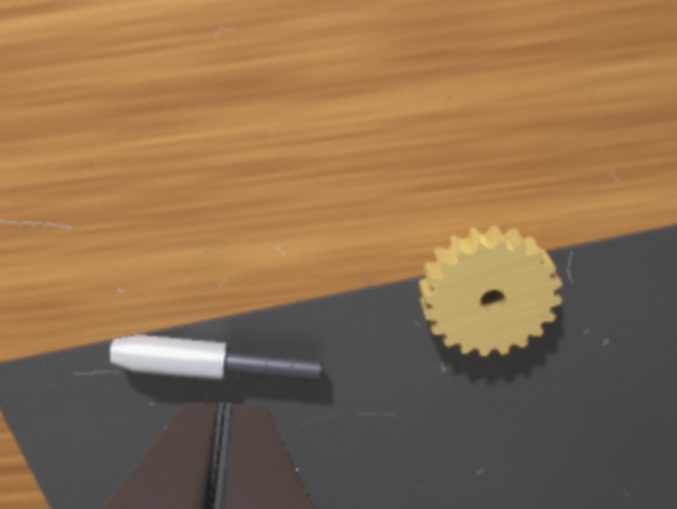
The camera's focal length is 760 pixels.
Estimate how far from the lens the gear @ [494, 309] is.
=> approx. 22.4 centimetres
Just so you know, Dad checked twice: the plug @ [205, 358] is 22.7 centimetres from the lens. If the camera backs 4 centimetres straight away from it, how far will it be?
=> 26.7 centimetres
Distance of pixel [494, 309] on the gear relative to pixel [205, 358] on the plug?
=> approx. 8.6 centimetres
